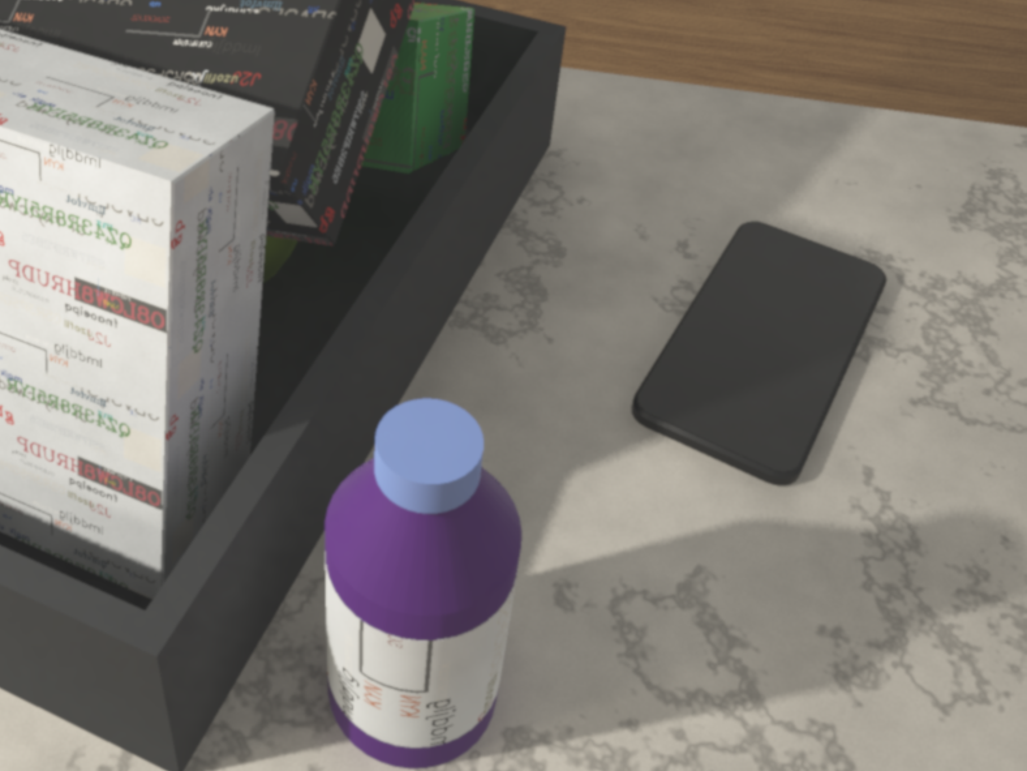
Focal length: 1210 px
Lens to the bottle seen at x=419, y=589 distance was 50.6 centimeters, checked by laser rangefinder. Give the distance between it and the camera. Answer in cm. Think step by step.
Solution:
Distance = 50.6 cm (your figure)
Answer: 50.6 cm
